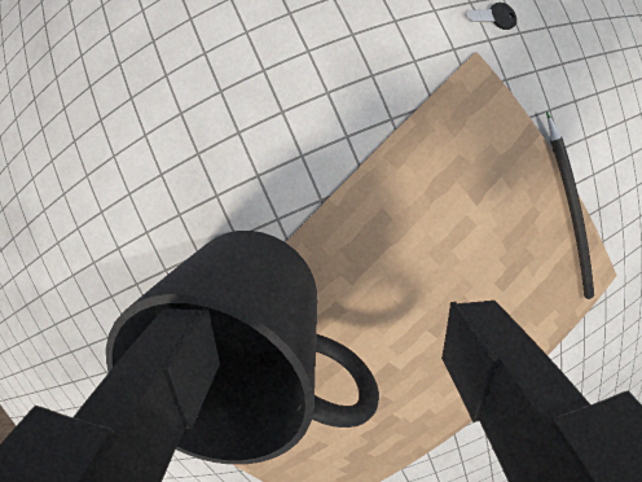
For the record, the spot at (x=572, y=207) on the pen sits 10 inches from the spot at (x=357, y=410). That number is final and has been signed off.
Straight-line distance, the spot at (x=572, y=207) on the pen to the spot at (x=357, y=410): 10 inches.
